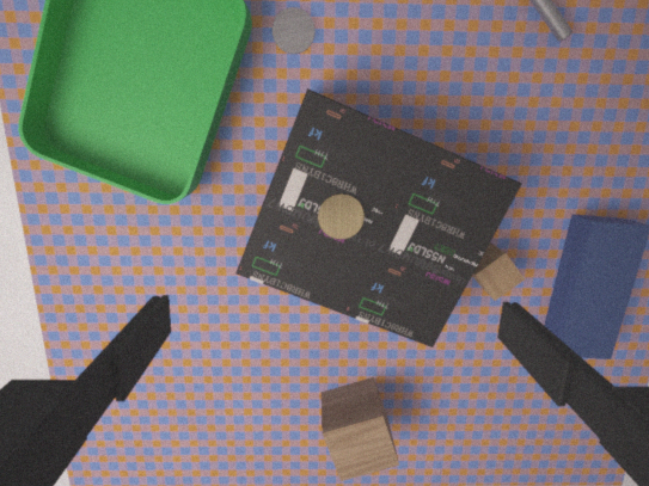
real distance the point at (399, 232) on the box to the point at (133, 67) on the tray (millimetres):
181
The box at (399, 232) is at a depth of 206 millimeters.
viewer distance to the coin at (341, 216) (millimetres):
201
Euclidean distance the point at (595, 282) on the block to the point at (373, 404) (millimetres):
152
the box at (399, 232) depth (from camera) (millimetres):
206
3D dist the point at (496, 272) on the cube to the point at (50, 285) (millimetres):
272
